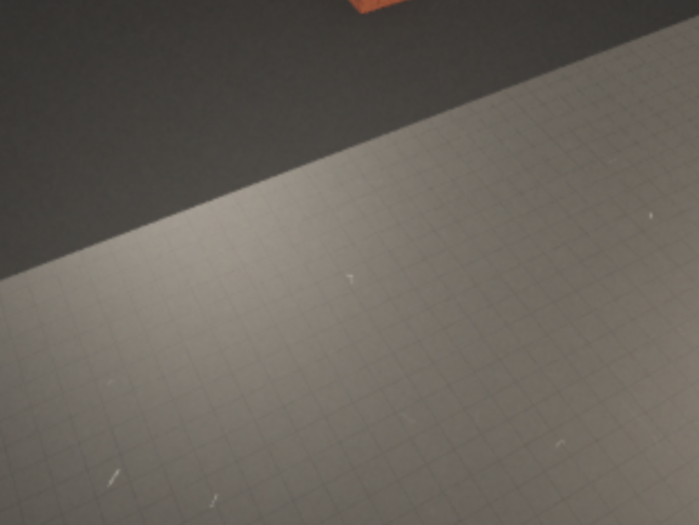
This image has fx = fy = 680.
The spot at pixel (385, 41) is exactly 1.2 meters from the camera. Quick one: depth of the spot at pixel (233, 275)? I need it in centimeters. 17.3 centimetres
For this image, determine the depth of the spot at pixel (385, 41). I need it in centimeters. 120 centimetres
